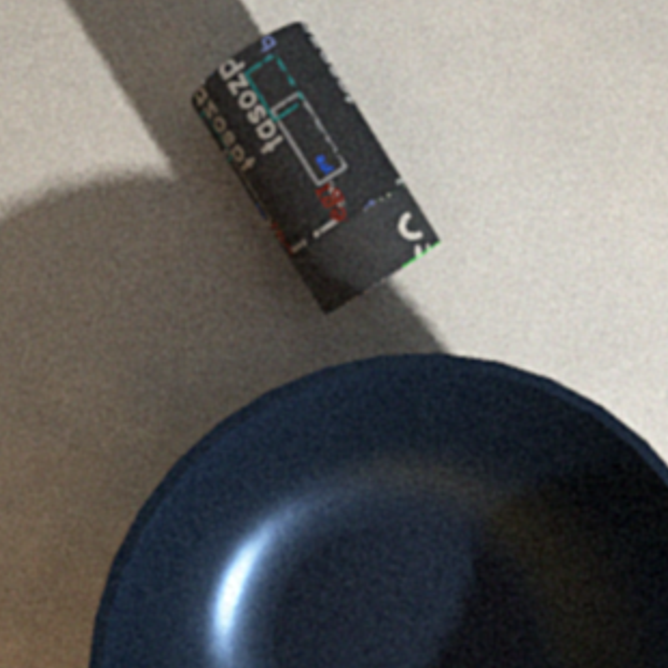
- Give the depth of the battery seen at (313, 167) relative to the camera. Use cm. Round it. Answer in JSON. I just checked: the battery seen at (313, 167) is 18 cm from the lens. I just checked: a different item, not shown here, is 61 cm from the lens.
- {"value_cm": 18}
